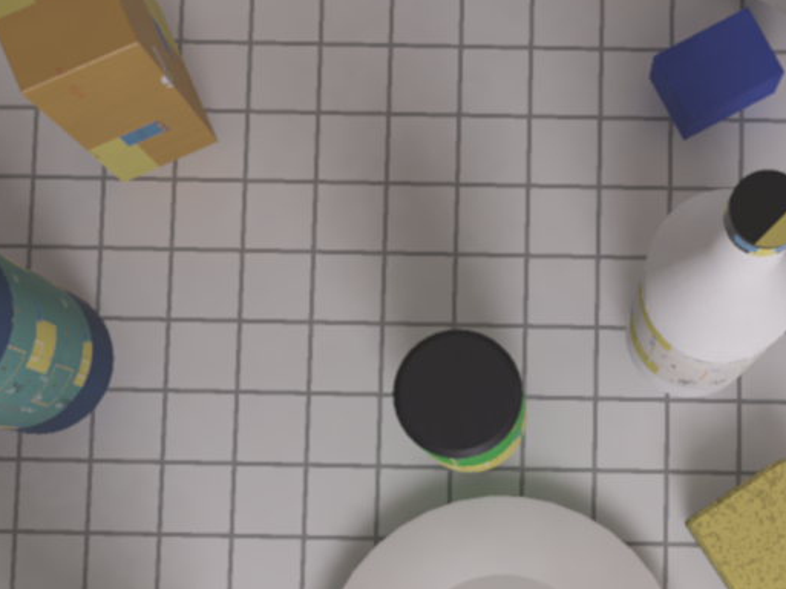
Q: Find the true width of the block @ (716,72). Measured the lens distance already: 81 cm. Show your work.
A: Distance from the camera = 81.0 cm (as stated)
Edges: (663, 101), (770, 44)
Size in pixels = sqrt((770 - 663)^2 + (101 - 44)^2) = 121 px
Focal length: about 1400 px
Physical size = distance from the camera * size in pixels / focal length = 81.0 * 121 / 1400 = 7.0 cm
